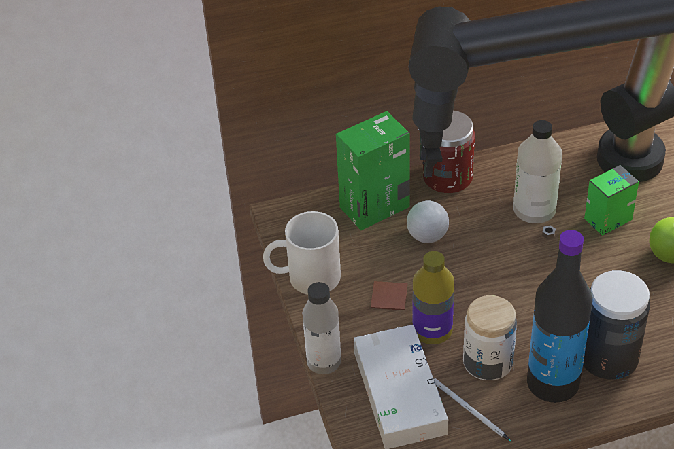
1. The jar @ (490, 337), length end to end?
0.12 meters
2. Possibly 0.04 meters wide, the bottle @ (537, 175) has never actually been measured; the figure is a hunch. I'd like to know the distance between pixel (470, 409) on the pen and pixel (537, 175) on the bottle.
0.4 meters
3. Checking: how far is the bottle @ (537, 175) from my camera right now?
2 meters
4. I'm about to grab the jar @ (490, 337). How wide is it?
0.07 meters
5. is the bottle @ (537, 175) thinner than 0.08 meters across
yep
